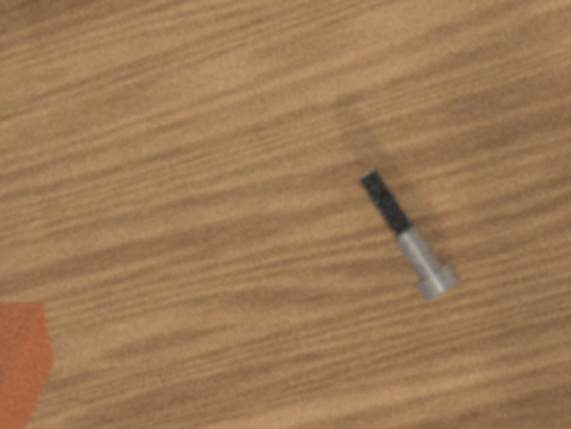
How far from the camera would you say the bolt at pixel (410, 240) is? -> ~28.1 cm
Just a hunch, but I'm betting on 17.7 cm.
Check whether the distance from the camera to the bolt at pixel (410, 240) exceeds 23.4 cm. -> yes
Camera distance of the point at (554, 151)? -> ~27.8 cm
